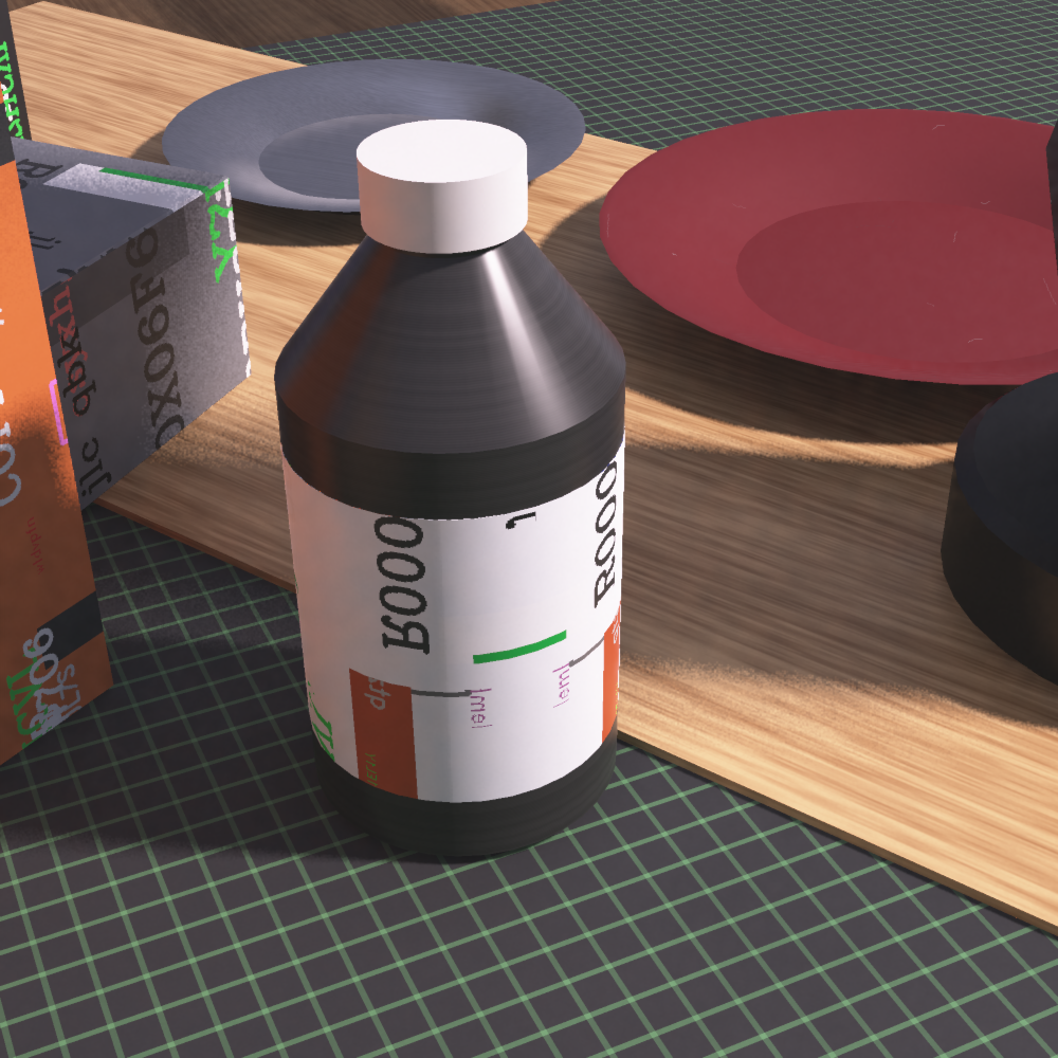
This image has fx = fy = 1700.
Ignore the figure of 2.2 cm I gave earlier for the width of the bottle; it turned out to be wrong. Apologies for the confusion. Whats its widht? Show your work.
Depth ~ 32.3 cm
Edges: (285, 487), (622, 487)
Apparent span = 622 - 285 = 337 px
Actual span = depth * apparent span / focal length = 32.3 * 337 / 1700 = 6.4 cm
